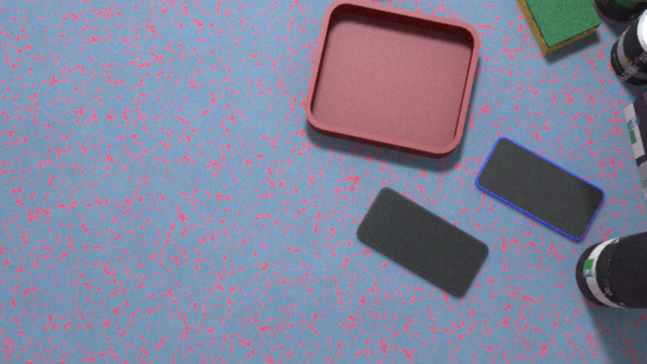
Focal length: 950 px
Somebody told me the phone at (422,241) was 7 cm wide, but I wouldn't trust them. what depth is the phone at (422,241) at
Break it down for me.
Real span ≈ 6.9 cm
Edge pixels: (407, 267), (437, 216)
Apparent span = √((437 - 407)² + (267 - 216)²) = 59 px
Distance from the camera = focal length · real span / apparent span = 950 · 6.9 / 59 = 111.1 cm
